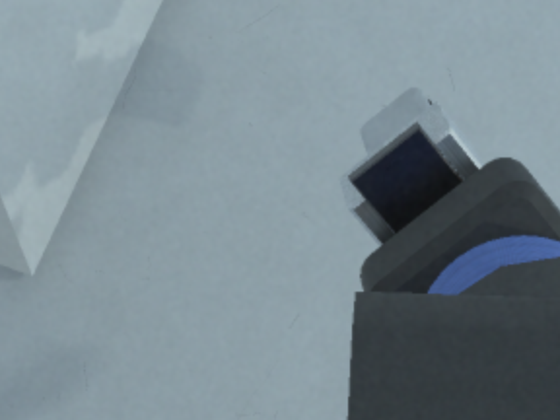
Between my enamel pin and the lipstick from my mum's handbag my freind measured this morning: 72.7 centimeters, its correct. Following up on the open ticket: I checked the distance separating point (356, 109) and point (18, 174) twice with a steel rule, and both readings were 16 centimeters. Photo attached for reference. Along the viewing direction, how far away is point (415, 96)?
68.5 centimeters
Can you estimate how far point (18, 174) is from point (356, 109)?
16 centimeters
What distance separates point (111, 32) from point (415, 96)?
17.5 centimeters
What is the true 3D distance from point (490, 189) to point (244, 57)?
32.4 centimeters
